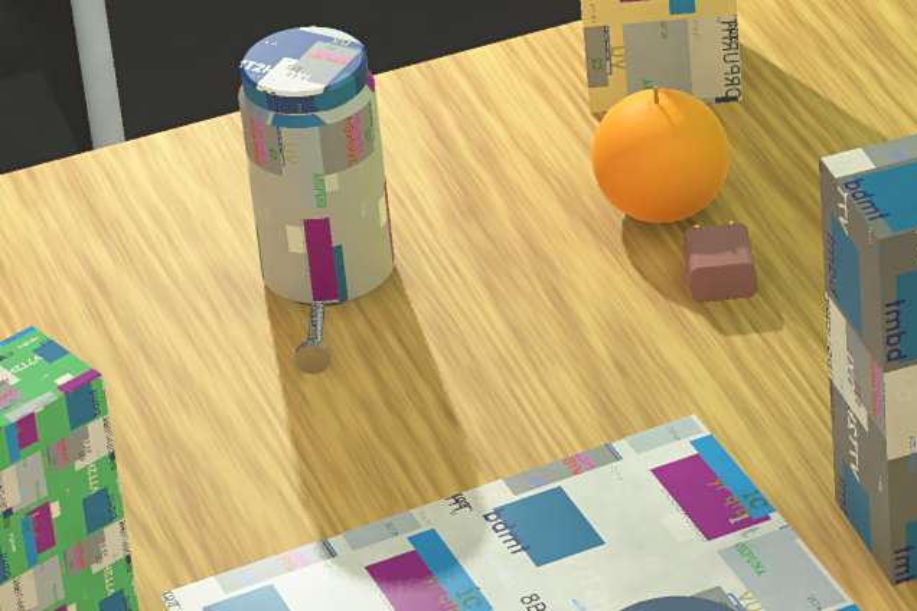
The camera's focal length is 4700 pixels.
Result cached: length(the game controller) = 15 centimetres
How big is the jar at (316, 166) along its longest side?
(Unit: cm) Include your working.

Distance ≈ 251.9 cm
Endpoints: (299, 27), (333, 305)
Apparent size = √((333 - 299)² + (305 - 27)²) = 280 px
Actual size = distance × apparent size / focal length = 251.9 × 280 / 4700 = 15.0 cm
